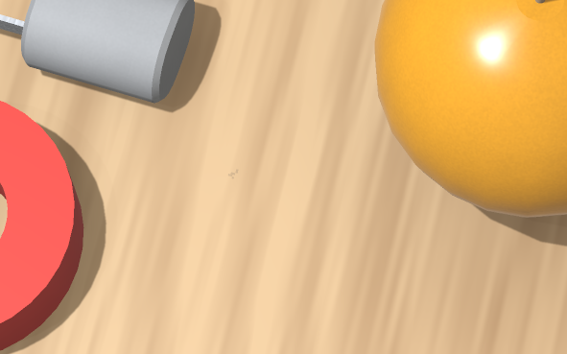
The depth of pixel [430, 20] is 60.2 centimetres.
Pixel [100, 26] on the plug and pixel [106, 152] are 3.5 centimetres apart.
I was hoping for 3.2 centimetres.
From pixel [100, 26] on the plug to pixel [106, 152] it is 3.5 centimetres.
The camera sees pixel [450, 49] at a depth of 59.8 centimetres.
